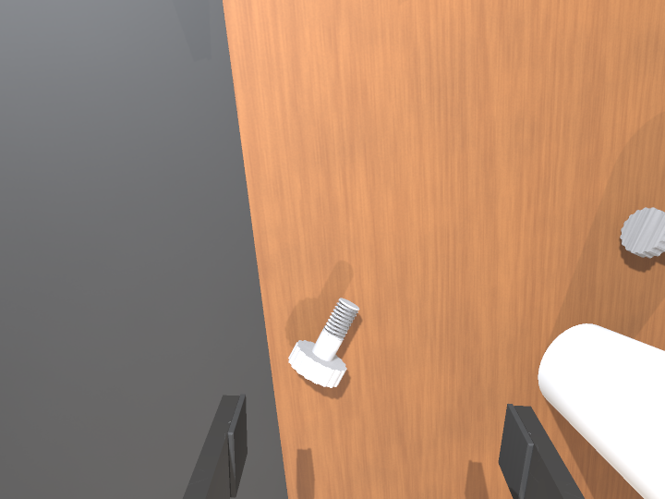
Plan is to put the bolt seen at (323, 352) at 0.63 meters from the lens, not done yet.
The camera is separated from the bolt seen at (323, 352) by 0.211 meters.
